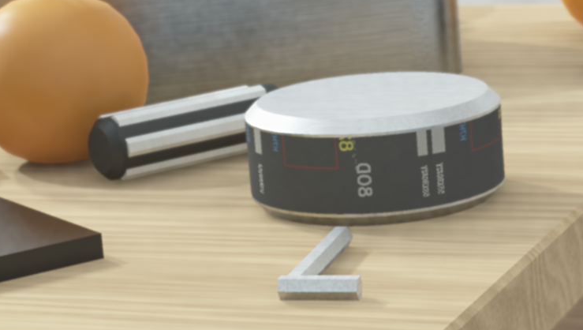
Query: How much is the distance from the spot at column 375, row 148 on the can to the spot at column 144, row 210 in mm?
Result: 96
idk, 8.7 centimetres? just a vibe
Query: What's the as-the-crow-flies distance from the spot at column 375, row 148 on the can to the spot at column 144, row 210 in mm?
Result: 96
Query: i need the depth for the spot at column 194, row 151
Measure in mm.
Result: 786
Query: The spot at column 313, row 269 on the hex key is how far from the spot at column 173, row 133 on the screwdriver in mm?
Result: 165
